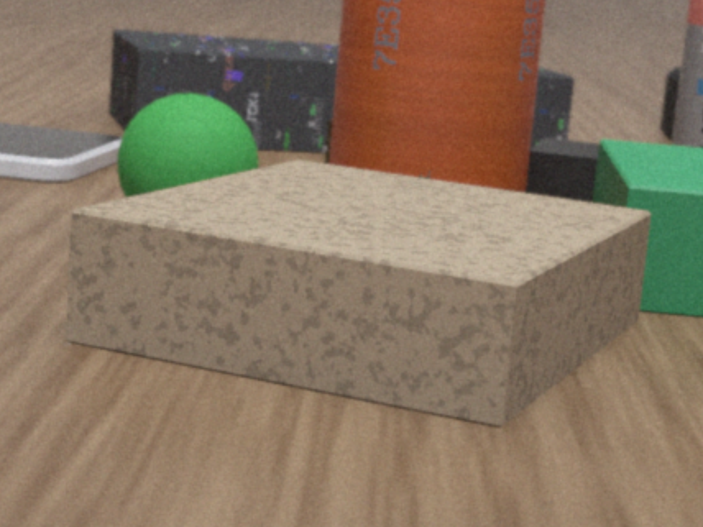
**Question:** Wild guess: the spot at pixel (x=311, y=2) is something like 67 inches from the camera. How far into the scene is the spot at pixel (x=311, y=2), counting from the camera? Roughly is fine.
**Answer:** 74 inches

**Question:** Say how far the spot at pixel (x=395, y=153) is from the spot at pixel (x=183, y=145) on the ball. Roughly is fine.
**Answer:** 3 inches

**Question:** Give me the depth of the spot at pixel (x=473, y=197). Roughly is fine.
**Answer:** 16 inches

